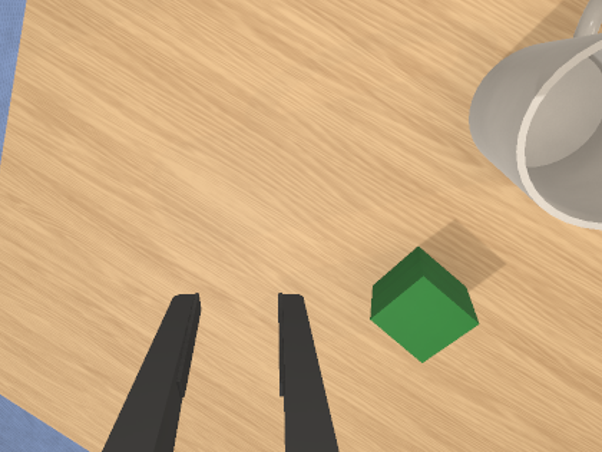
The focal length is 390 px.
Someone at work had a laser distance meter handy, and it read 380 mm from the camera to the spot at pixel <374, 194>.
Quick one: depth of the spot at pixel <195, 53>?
365 mm
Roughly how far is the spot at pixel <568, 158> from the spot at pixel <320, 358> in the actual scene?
310 mm
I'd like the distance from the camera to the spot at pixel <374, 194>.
380 mm
